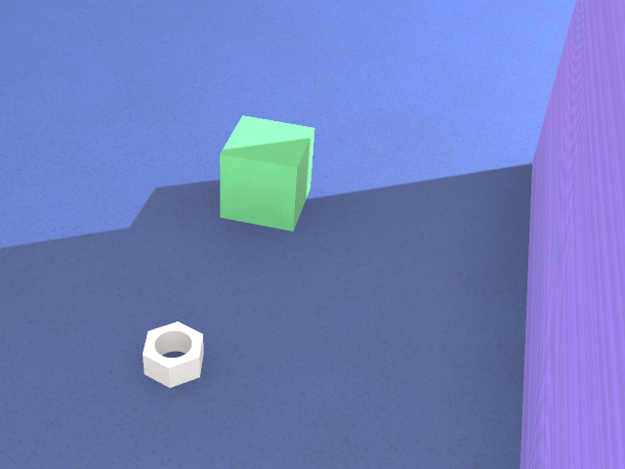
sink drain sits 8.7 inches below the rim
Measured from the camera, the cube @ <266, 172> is 13.5 inches away.
